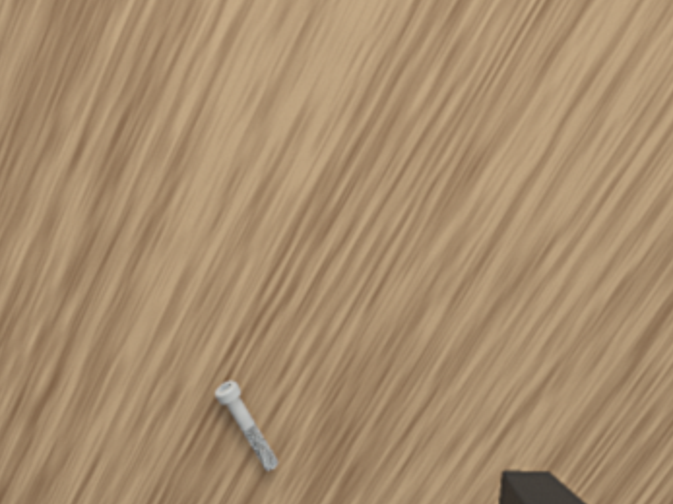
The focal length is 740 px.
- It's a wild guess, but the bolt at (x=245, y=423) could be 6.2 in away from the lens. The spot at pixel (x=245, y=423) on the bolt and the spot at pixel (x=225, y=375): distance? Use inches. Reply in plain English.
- The distance is about 0.5 in.
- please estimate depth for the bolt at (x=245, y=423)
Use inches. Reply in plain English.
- It's roughly 7.4 in from the lens.
